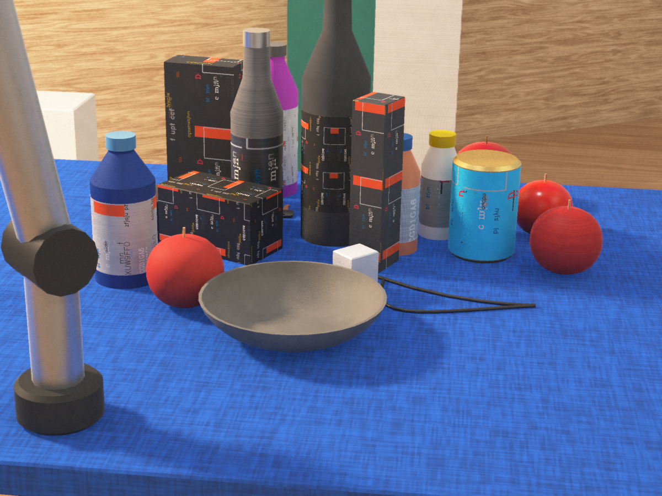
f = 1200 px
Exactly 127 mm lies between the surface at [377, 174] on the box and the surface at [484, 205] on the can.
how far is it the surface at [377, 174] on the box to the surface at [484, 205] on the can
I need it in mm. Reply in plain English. Measured in 3D, the distance from the surface at [377, 174] on the box to the surface at [484, 205] on the can is 127 mm.
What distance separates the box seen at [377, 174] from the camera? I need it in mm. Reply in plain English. The box seen at [377, 174] has a depth from the camera of 1238 mm.
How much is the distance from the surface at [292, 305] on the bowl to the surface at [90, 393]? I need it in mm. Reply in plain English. The direct distance between the surface at [292, 305] on the bowl and the surface at [90, 393] works out to 284 mm.
